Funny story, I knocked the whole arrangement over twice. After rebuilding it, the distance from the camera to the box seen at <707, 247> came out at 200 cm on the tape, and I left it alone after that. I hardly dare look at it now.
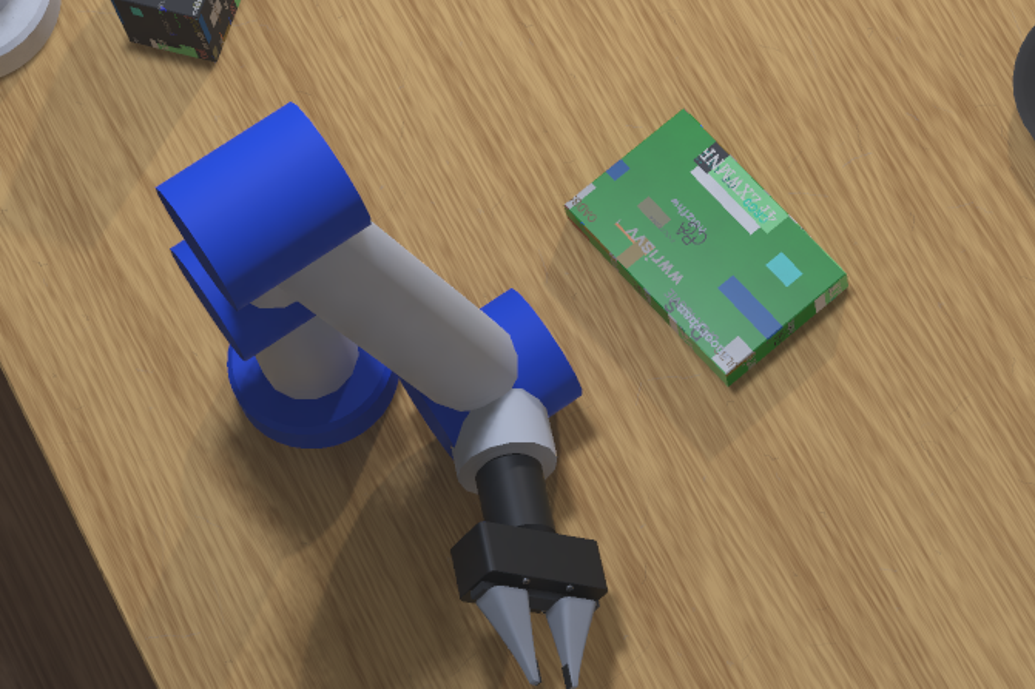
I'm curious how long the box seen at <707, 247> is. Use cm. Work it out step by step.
Depth ≈ 200.0 cm (given)
Endpoints: (622, 157), (790, 334)
Size in the image = sqrt((790 - 622)^2 + (334 - 157)^2) = 244 px
Focal length ≈ 4030 px
Physical size = depth * size in the image / focal length = 200.0 * 244 / 4030 = 12.1 cm
